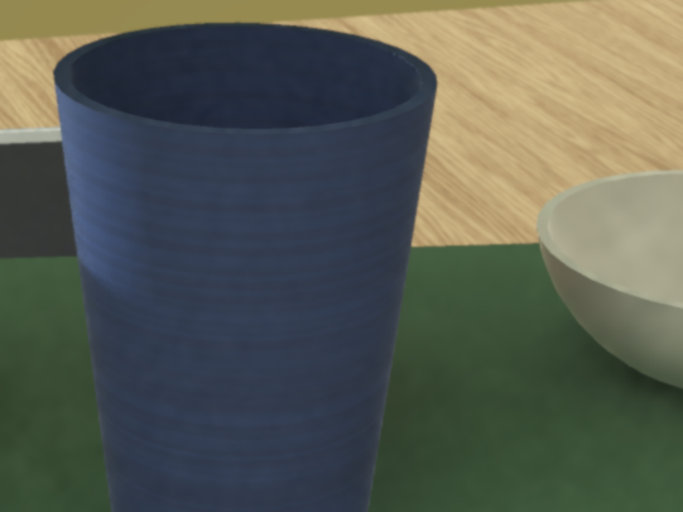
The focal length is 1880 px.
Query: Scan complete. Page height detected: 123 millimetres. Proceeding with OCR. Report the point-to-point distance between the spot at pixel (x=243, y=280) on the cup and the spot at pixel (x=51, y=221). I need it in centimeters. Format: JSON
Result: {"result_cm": 104.4}
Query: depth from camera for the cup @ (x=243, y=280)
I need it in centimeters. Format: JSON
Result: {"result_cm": 34.3}
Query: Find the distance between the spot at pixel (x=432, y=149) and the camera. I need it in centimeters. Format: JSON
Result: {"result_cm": 481.7}
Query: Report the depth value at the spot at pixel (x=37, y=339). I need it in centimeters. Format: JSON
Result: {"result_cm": 50.3}
